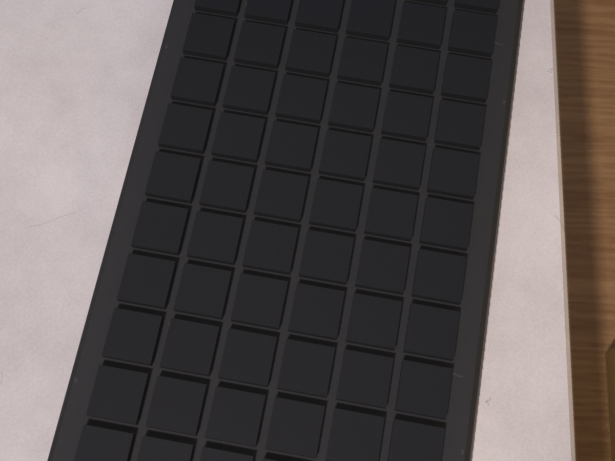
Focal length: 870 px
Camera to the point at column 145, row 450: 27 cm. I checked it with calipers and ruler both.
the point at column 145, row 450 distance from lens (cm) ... 27
